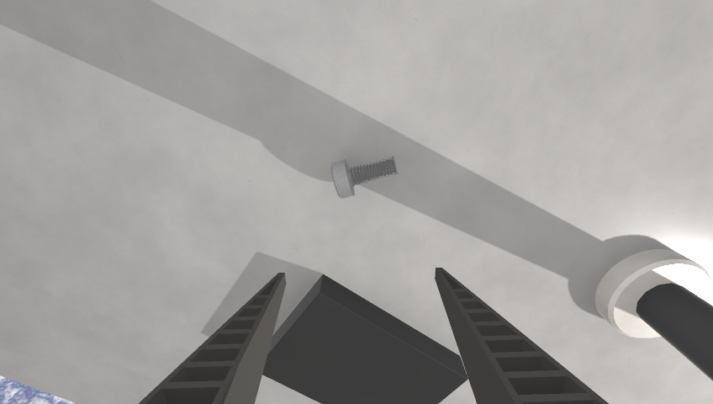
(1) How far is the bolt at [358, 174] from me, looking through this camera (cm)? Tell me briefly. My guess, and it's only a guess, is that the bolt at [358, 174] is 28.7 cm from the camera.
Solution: The bolt at [358, 174] is at a depth of 23.8 cm.
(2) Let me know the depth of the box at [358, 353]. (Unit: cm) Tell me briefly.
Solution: The scene depth at the box at [358, 353] is 29.6 cm.
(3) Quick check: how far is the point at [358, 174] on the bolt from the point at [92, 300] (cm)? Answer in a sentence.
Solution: From the point at [358, 174] on the bolt to the point at [92, 300] it is 30.3 cm.
